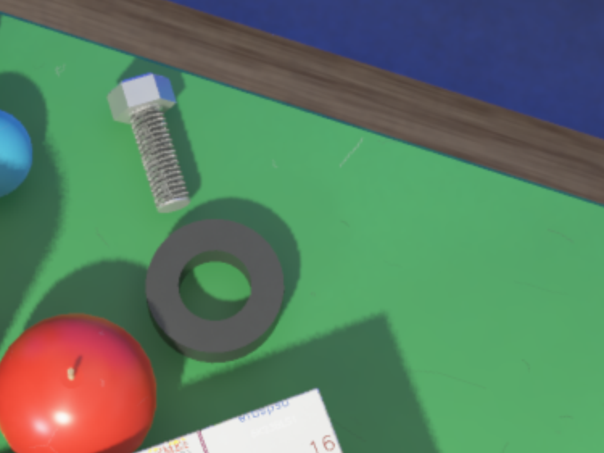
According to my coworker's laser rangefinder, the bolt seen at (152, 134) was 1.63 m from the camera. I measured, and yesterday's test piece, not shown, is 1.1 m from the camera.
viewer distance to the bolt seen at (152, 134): 1.63 m
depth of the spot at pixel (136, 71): 1.66 m
